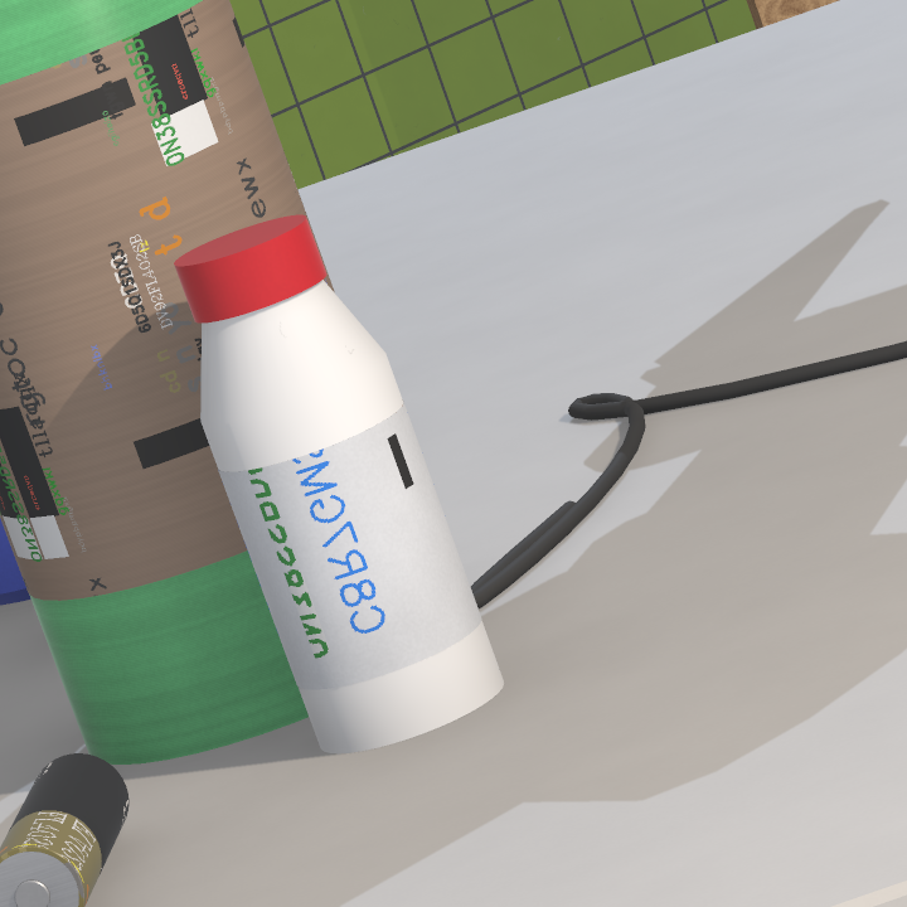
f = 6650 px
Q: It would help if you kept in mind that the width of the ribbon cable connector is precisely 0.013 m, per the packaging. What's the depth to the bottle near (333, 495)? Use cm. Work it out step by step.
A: True size ≈ 4.2 cm
Edge pixels: (234, 516), (419, 449)
Apparent size = √((419 − 234)² + (516 − 449)²) = 197 px
Depth = focal length × true size / apparent size = 6650 × 4.2 / 197 = 141.8 cm
